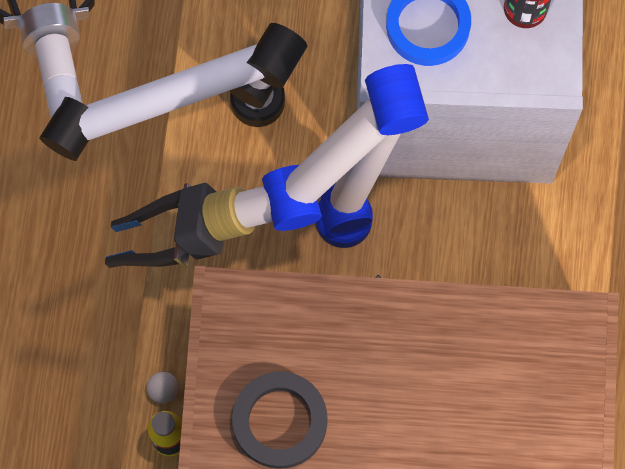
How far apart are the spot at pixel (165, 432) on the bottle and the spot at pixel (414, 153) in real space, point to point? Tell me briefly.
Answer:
Close to 0.5 meters.
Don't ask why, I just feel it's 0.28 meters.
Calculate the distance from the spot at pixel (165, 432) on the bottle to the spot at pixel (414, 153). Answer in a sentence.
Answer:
It comes to 0.5 meters.
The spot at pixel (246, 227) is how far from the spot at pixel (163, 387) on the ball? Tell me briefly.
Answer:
Somewhere around 0.32 meters.
